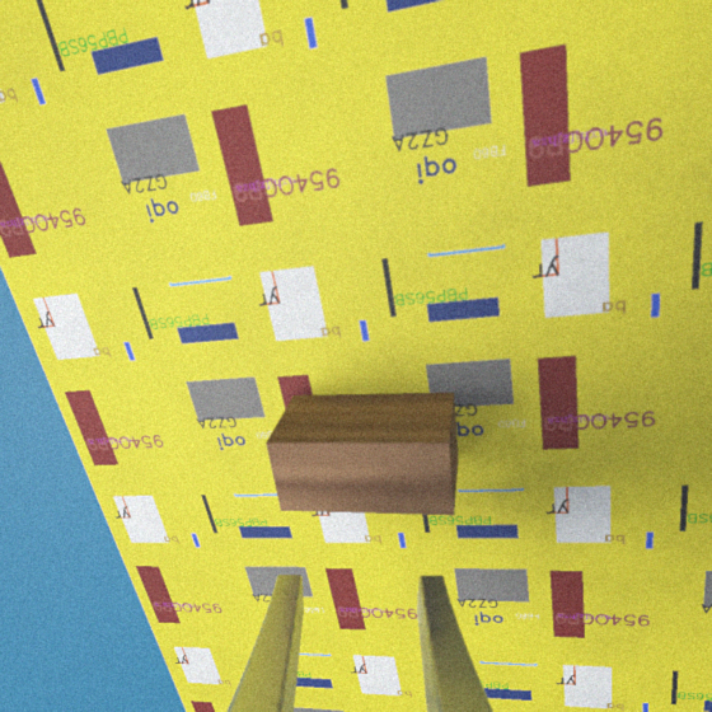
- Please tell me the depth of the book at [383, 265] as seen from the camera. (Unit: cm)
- around 12.3 cm
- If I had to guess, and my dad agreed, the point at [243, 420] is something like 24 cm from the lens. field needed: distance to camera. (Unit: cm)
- around 14.6 cm
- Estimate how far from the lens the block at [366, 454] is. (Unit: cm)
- around 11.9 cm
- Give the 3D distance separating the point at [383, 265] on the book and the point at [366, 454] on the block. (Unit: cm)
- around 3.8 cm
